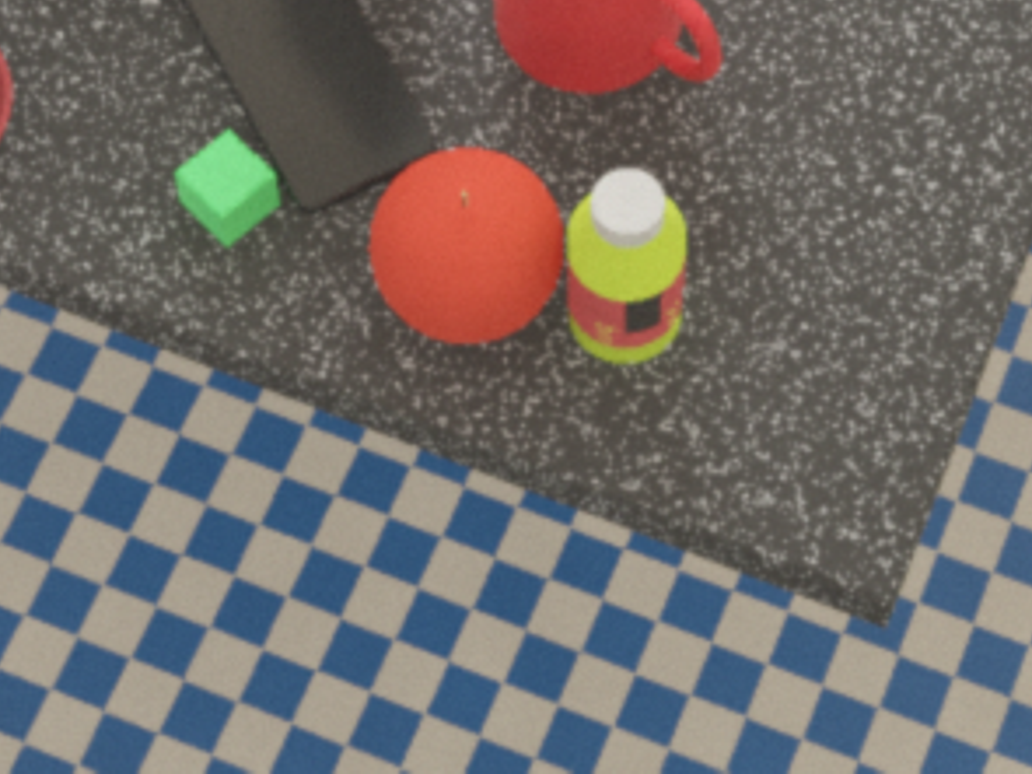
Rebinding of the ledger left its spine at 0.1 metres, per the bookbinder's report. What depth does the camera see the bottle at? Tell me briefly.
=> About 1.48 metres from the camera.
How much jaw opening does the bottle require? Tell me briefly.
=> Something like 0.05 metres.
